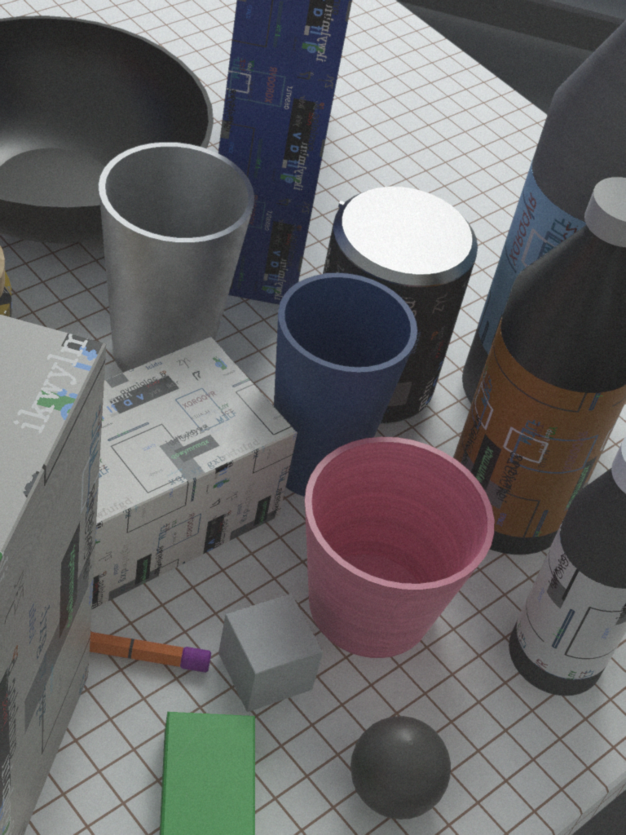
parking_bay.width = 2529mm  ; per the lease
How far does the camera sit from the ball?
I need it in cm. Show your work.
Actual span ≈ 4.2 cm
Opposite edges: (350, 767), (450, 767)
Apparent span = 450 − 350 = 100 px
Focal length ≈ 1390 px
Distance = focal length × actual span / apparent span = 1390 × 4.2 / 100 = 58.4 cm
